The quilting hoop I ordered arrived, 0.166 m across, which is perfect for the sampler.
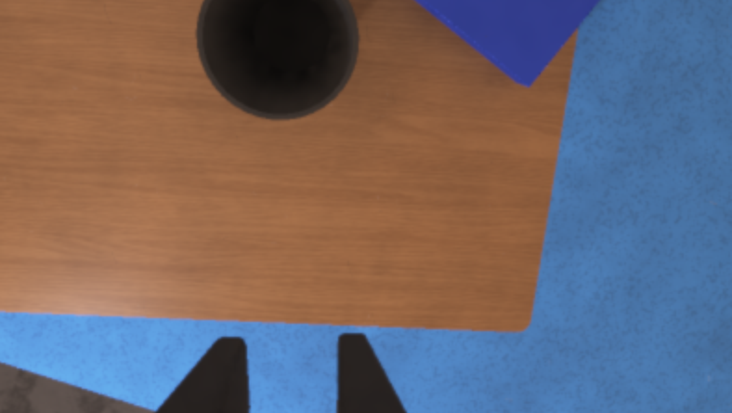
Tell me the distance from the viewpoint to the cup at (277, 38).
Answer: 0.384 m
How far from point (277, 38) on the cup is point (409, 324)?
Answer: 0.236 m
